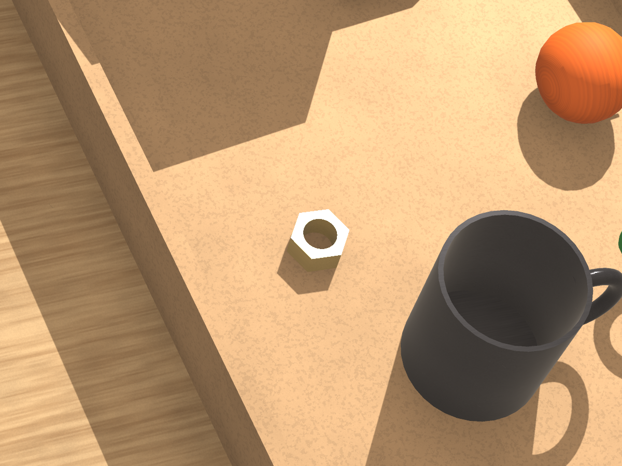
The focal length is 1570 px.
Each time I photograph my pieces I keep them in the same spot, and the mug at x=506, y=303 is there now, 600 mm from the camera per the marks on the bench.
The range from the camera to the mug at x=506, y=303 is 600 mm.
